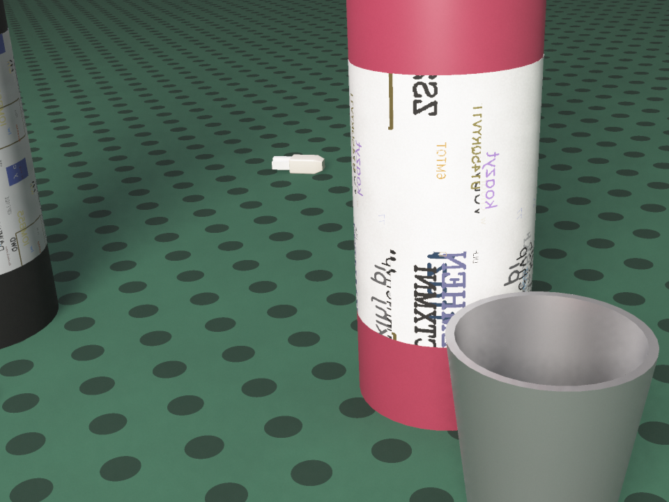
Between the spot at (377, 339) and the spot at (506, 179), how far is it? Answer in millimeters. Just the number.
88
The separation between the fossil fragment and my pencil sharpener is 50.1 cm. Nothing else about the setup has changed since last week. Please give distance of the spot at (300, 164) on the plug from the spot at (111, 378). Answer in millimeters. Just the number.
320
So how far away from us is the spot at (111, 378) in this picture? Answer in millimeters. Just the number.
418
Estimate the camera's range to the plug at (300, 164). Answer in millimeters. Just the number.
699
